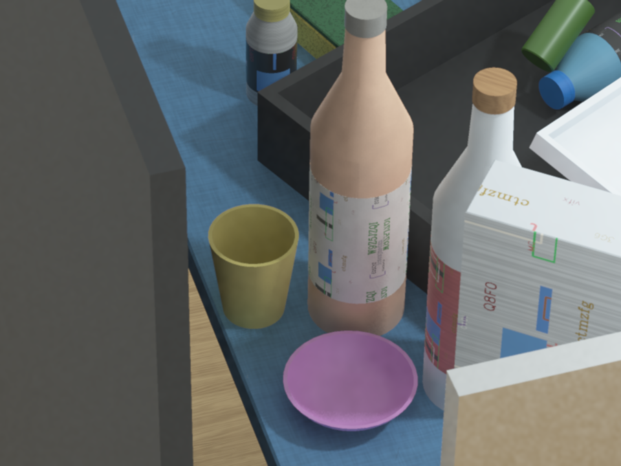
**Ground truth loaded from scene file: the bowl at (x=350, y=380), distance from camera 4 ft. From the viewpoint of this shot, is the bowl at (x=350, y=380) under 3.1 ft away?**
no

